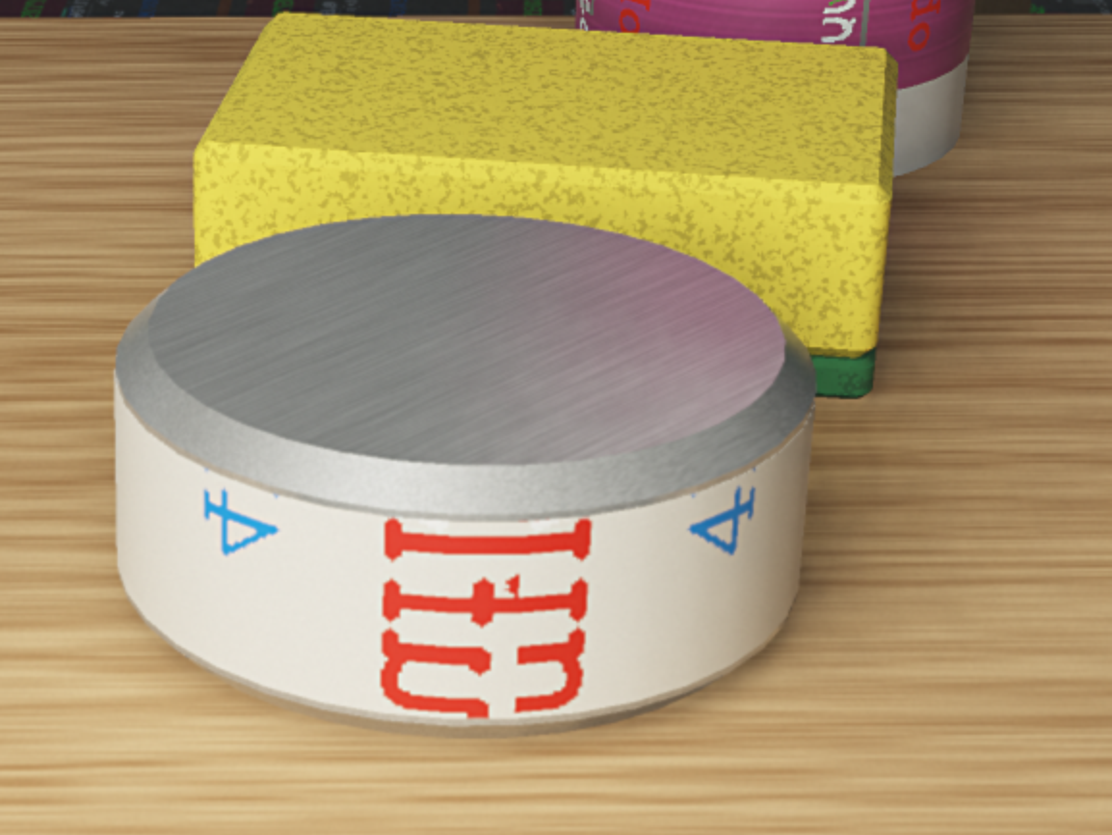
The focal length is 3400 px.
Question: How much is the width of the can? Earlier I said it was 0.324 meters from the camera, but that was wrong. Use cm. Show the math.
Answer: Distance from the camera: about 40.4 cm
Opposite edges: (116, 476), (808, 476)
Size in the image = 808 - 116 = 692 px
Real size = distance from the camera * size in the image / focal length = 40.4 * 692 / 3400 = 8.2 cm
